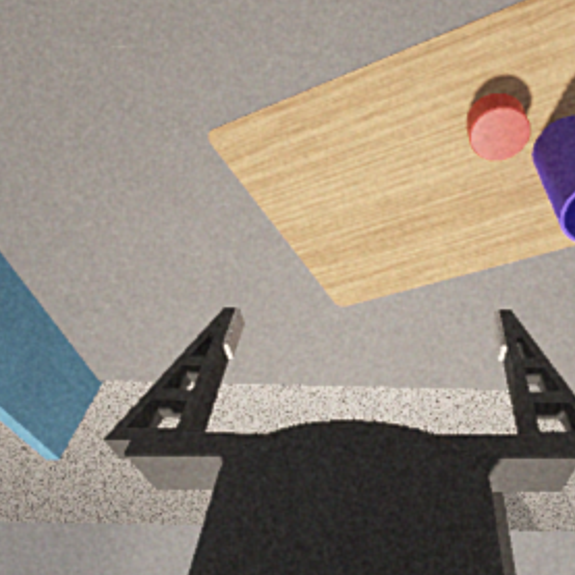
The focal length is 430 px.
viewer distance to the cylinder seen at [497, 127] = 0.331m
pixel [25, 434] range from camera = 0.736m
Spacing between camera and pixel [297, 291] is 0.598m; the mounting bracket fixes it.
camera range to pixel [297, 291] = 0.598m
